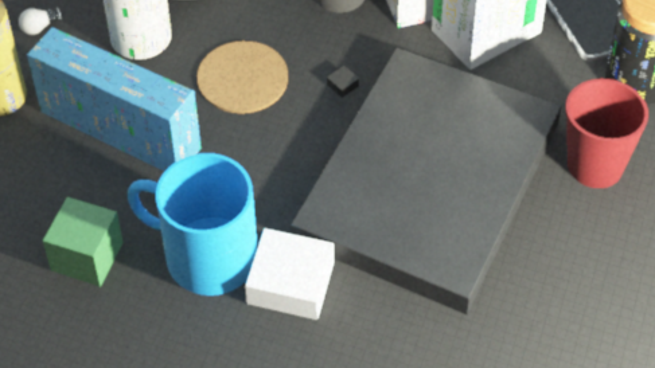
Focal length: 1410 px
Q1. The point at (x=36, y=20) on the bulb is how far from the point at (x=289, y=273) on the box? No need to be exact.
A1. Approximately 0.4 m.

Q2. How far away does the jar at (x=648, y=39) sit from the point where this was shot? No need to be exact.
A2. It's about 1.3 m away.

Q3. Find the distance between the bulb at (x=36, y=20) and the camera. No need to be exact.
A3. Roughly 1.5 m from the viewpoint.

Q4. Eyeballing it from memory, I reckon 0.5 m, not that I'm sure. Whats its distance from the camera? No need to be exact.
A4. About 1.5 m.

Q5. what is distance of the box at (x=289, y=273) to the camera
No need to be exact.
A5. Looks like 1.3 m.

